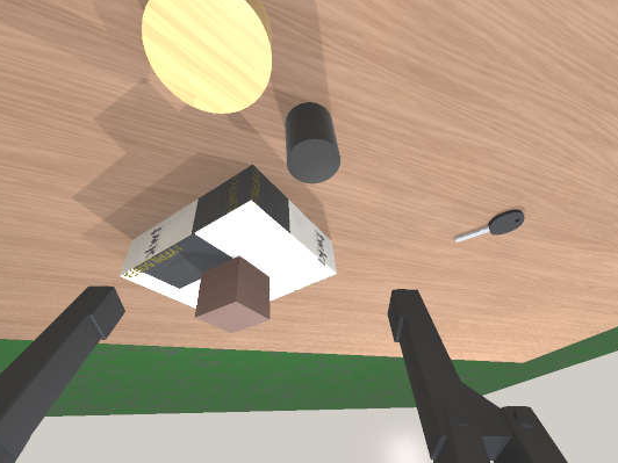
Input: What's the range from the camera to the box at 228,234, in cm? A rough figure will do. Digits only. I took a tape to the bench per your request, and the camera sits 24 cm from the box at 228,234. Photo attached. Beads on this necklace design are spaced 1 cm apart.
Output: 24
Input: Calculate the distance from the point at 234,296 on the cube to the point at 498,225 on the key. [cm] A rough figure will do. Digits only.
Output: 27
